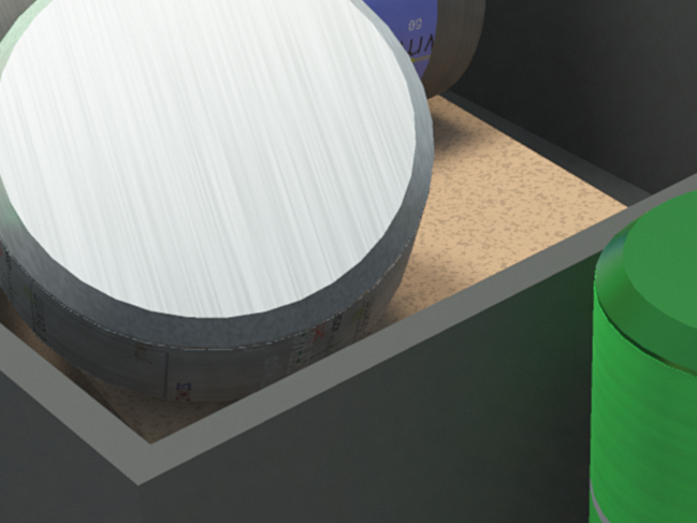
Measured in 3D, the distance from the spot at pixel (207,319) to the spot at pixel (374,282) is 32 mm.
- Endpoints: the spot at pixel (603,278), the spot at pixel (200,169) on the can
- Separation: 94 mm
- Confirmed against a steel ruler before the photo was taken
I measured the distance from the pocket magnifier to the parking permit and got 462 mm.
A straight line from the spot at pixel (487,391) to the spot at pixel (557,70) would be 271 mm long.
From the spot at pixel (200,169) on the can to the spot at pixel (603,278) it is 94 mm.
